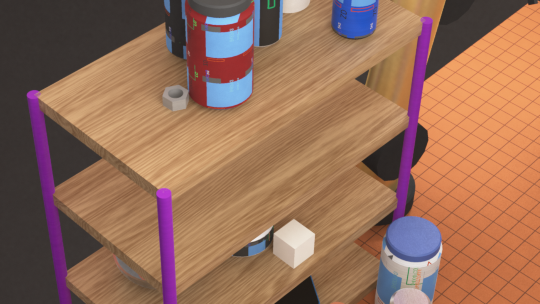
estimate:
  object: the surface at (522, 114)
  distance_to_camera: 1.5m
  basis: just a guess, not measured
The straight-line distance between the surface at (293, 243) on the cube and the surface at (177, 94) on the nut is 0.3m.
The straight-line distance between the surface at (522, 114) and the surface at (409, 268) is 0.5m.
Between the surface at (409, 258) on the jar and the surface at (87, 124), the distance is 0.5m.
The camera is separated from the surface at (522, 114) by 1.9m.
